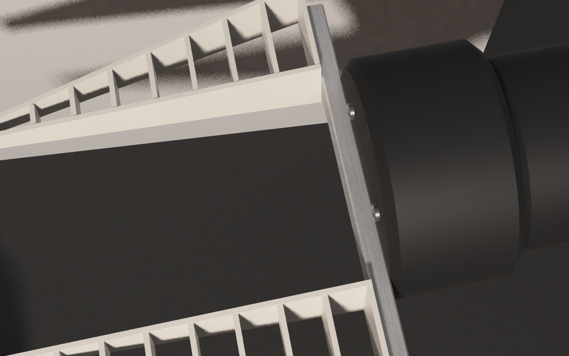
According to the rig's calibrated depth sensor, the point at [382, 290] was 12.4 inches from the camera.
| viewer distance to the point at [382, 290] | 12.4 inches. |
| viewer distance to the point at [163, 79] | 19.3 inches. |
